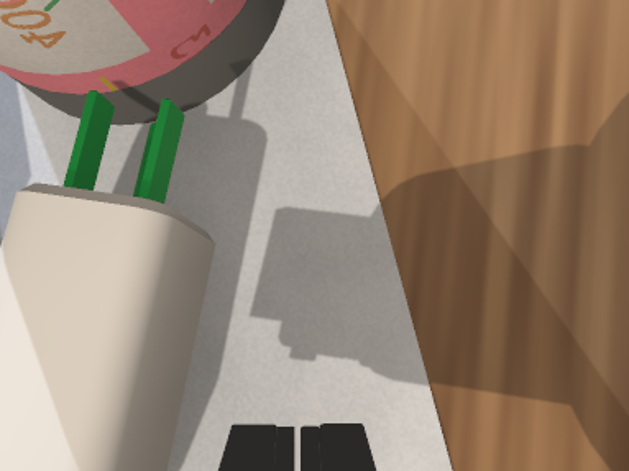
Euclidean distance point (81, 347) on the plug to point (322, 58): 0.069 m
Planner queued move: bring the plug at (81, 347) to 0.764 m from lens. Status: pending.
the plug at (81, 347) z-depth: 0.088 m
